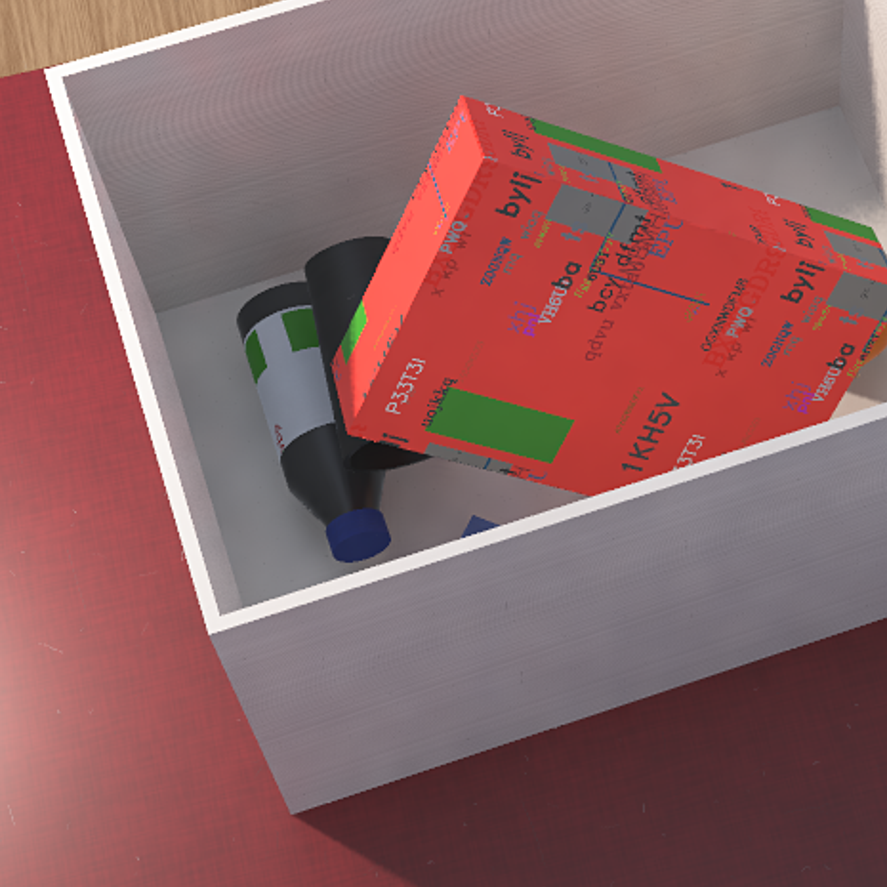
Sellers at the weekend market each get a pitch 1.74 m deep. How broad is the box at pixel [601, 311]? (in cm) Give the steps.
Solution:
Depth ≈ 127.8 cm
Edges: (384, 257), (838, 404)
Size in pixels = √((838 − 384)² + (404 − 257)²) = 477 px
Focal length ≈ 2720 px
True size = depth × size in pixels / focal length = 127.8 × 477 / 2720 = 22.4 cm
